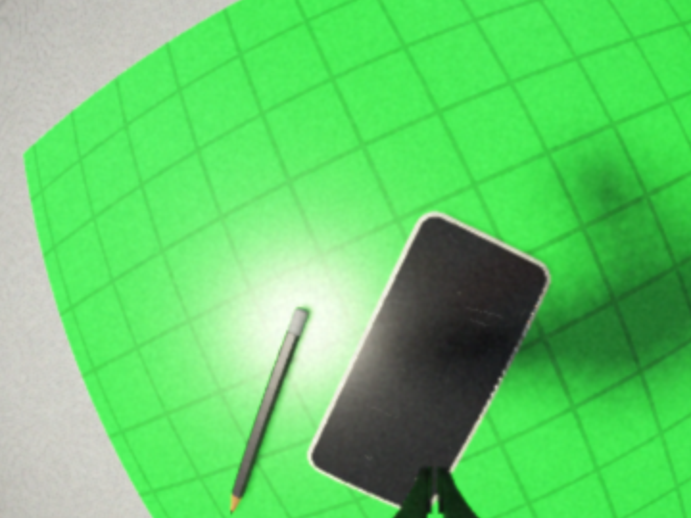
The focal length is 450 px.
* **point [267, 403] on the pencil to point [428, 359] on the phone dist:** 0.088 metres
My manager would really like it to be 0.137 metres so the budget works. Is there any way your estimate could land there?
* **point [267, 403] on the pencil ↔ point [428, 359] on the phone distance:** 0.088 metres
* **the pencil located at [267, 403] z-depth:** 0.227 metres
